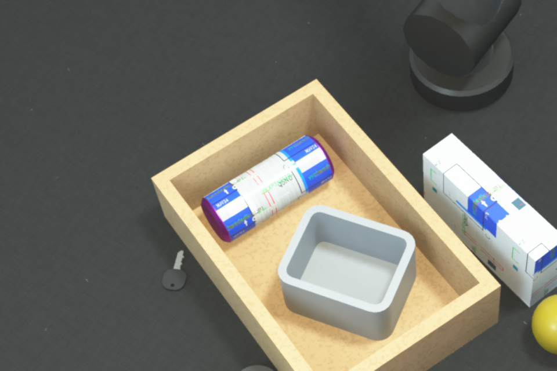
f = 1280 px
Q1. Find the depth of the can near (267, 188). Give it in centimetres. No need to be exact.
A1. approx. 128 cm

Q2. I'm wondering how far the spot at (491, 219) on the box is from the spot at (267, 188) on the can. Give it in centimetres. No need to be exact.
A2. approx. 23 cm

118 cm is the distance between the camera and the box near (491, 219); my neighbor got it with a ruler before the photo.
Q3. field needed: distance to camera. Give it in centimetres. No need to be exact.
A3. 118 cm

